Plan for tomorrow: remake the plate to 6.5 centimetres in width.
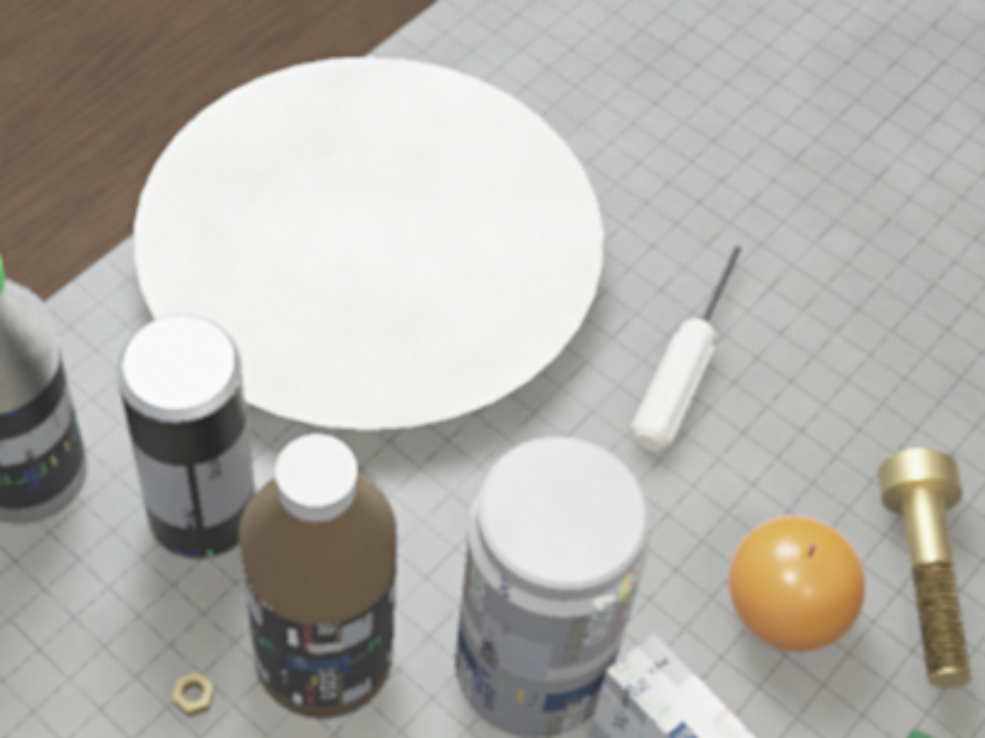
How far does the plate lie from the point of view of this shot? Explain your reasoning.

Physical size ≈ 24.5 cm
Edge pixels: (137, 244), (601, 244)
Apparent size = 601 - 137 = 464 px
Focal length ≈ 1670 px
Depth = focal length × physical size / apparent size = 1670 × 24.5 / 464 = 88.2 cm
